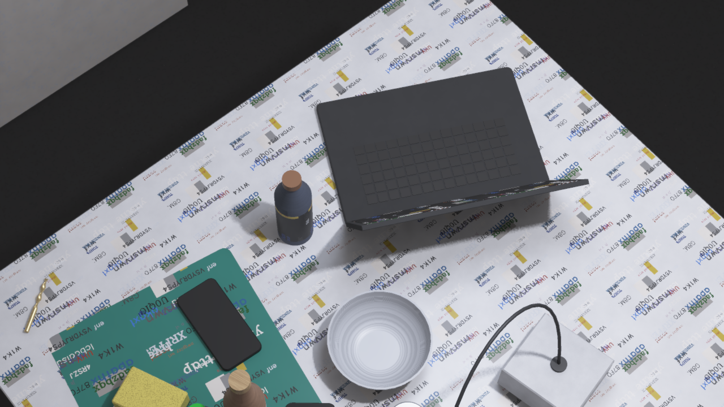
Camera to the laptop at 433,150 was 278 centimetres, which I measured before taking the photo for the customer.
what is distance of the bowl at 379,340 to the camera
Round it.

259 centimetres

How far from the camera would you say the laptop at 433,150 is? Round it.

278 centimetres

